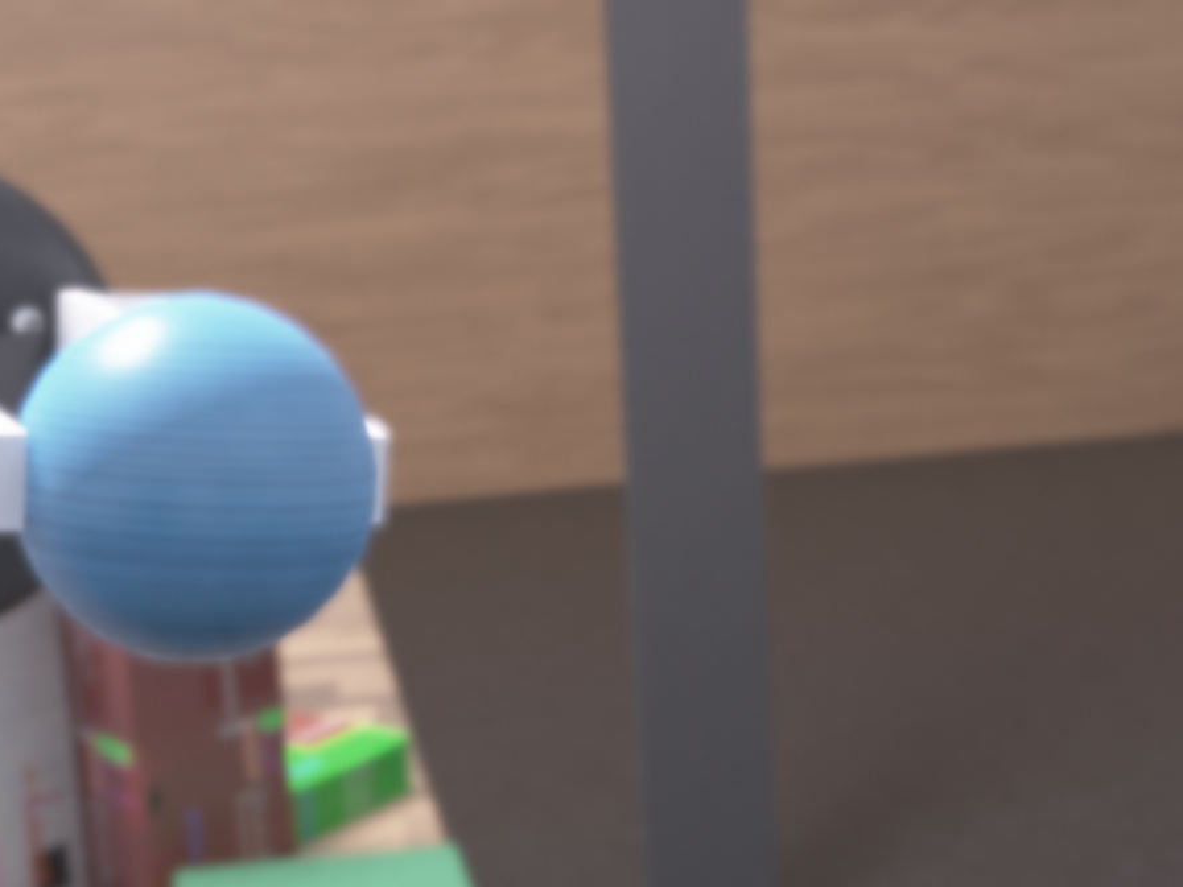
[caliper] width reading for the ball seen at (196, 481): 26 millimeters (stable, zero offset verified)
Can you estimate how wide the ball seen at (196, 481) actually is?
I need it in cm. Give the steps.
Physical span = 2.6 cm (from the question)
Answer: 2.6 cm
